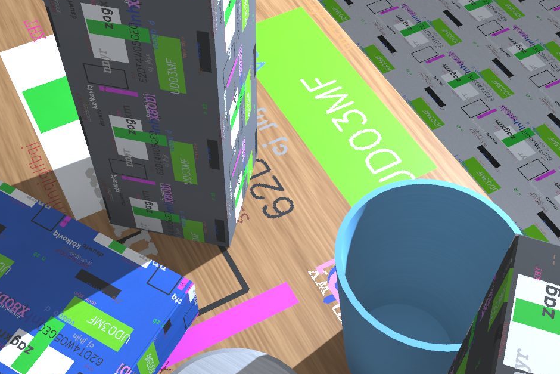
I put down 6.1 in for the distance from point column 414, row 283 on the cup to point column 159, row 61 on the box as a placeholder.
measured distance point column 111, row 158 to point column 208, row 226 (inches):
2.8
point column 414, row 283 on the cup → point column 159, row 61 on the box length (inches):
7.2
